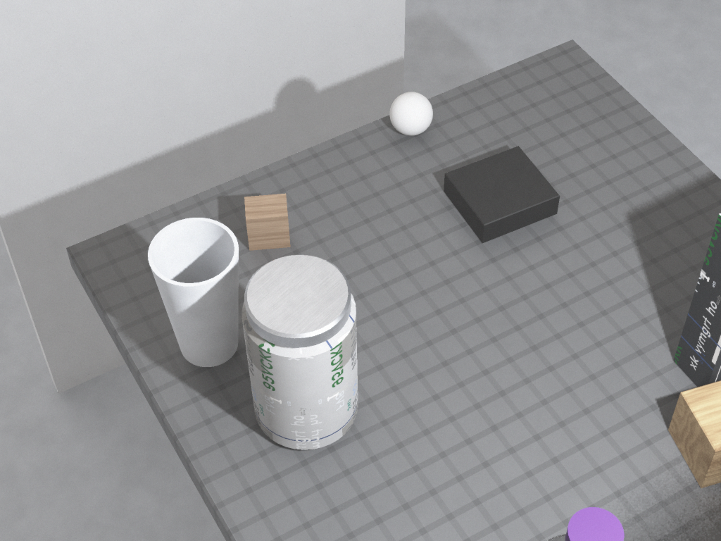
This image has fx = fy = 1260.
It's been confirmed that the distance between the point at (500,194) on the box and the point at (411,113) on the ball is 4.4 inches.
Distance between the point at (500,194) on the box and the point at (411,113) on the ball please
4.4 inches
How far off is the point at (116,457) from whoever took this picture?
62.8 inches
